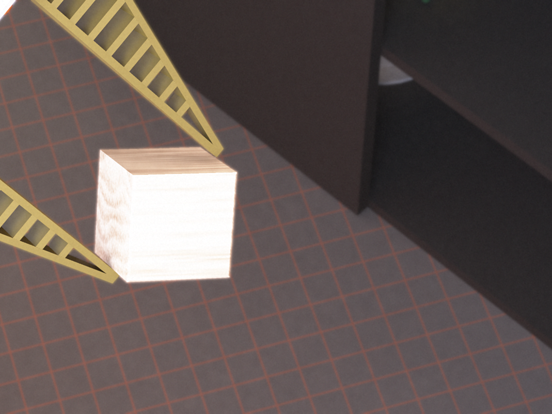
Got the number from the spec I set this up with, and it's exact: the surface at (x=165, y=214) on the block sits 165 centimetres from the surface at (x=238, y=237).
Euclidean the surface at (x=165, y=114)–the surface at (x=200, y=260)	6 centimetres
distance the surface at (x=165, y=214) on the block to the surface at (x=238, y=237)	165 centimetres
